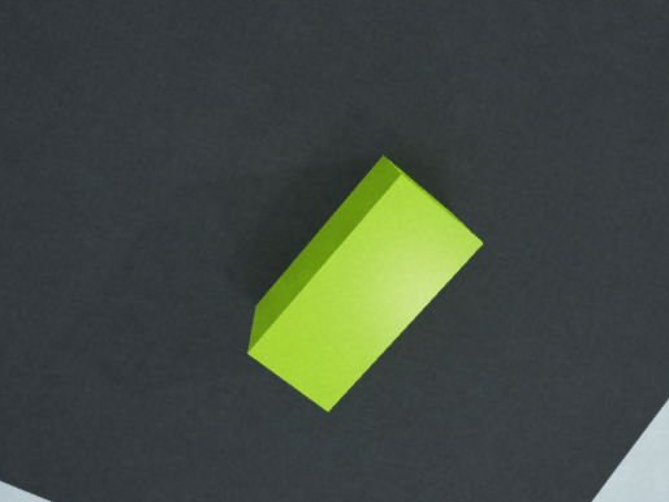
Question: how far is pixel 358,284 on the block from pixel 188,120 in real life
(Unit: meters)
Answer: 0.14 metres.

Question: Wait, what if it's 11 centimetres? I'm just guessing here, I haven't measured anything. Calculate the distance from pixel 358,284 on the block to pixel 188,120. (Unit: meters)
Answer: 0.14 metres.

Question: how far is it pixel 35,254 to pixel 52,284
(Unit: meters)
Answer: 0.021 metres.

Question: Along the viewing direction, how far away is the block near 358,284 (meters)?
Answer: 0.33 metres.

